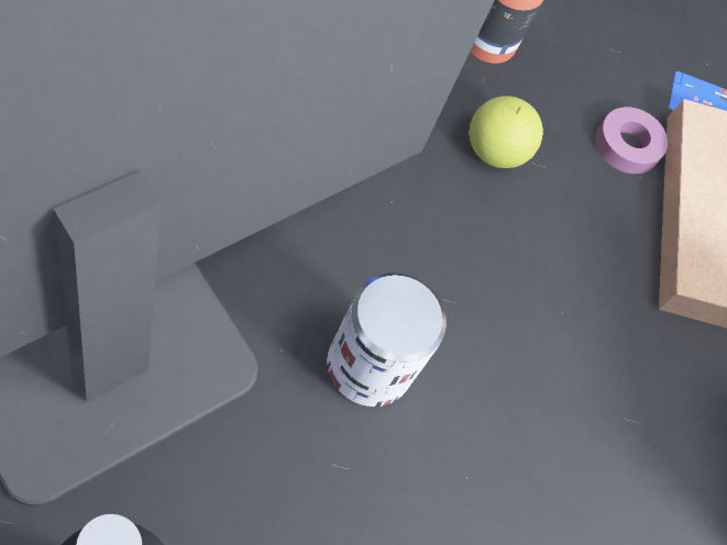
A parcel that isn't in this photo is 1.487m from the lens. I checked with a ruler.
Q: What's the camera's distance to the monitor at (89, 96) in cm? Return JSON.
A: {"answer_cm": 49.5}
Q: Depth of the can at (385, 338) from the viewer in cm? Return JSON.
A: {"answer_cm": 76.1}
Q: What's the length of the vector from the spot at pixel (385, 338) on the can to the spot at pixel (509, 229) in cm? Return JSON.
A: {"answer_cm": 25.1}
